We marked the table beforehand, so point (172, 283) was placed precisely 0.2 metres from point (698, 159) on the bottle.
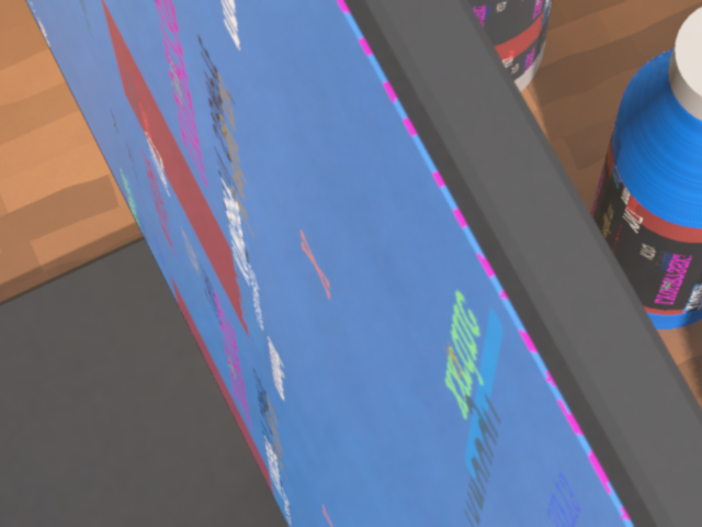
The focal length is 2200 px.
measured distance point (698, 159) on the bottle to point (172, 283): 0.2 metres
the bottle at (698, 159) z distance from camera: 0.81 metres
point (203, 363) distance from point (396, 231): 0.65 metres
